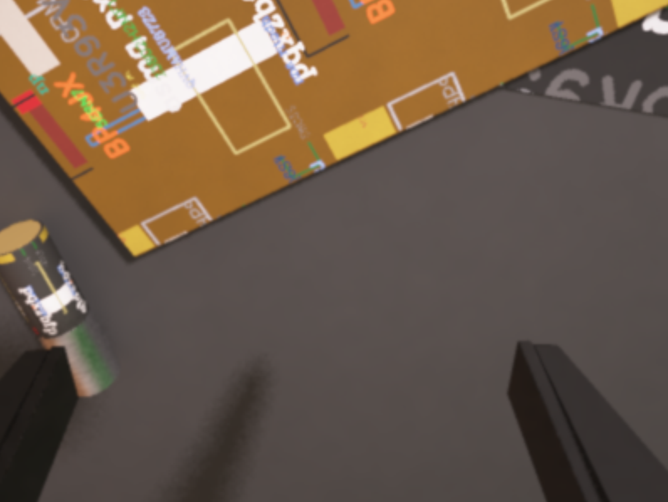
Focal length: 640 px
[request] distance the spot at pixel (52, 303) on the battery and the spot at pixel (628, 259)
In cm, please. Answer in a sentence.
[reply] Measured point to point, the spot at pixel (52, 303) on the battery and the spot at pixel (628, 259) are 21.5 cm apart.
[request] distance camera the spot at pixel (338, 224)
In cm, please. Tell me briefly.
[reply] The depth of the spot at pixel (338, 224) is 23.5 cm.
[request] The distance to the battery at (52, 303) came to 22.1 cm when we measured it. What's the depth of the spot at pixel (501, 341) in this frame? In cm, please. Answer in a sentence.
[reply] Along the camera's viewing axis, the spot at pixel (501, 341) is 27.6 cm out.
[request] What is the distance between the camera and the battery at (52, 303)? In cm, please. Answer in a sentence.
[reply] Along the camera's viewing axis, the battery at (52, 303) is 22.1 cm out.
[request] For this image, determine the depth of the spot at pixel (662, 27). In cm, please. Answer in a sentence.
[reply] The camera depth at the spot at pixel (662, 27) is 20.1 cm.
